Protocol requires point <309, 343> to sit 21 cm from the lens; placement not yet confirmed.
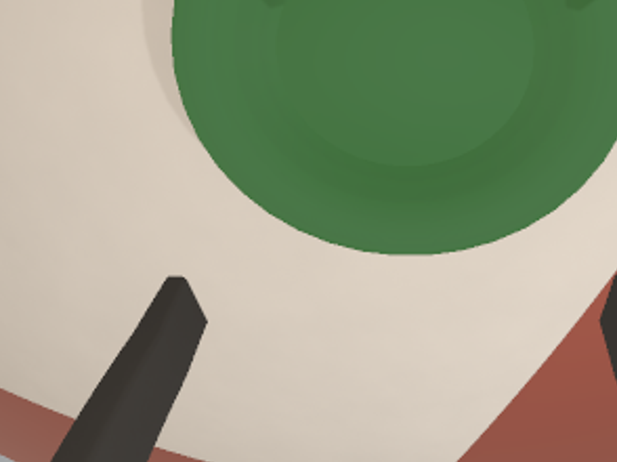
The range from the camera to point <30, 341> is 43 cm.
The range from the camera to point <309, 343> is 33 cm.
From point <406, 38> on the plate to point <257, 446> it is 41 cm.
